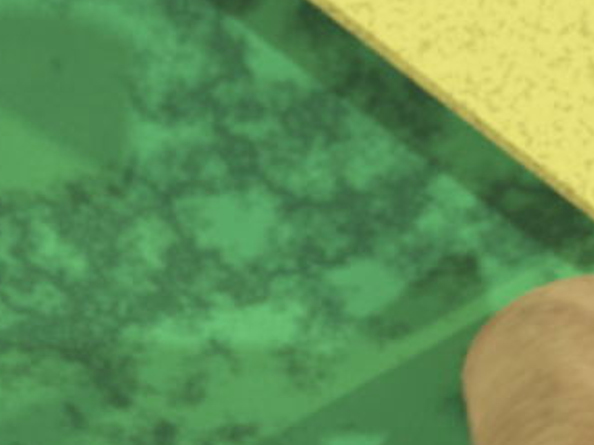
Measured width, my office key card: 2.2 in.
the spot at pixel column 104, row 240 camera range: 6.4 in
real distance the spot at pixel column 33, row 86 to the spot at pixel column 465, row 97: 2.7 in
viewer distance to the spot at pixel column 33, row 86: 5.8 in
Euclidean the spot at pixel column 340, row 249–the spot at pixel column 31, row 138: 2.1 in
